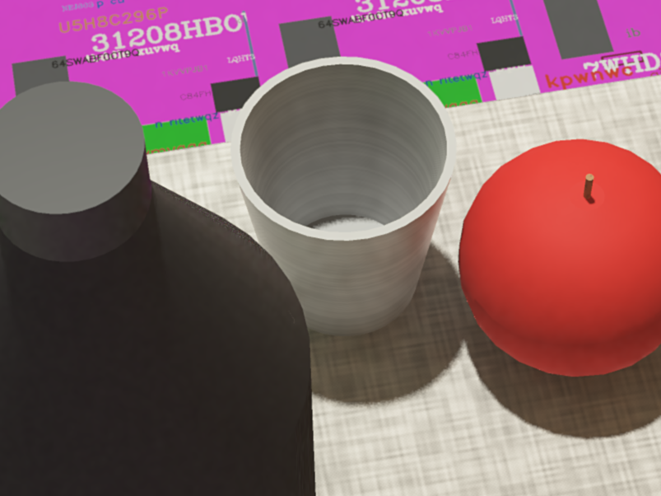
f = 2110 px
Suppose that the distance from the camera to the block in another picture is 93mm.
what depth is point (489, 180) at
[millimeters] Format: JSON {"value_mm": 694}
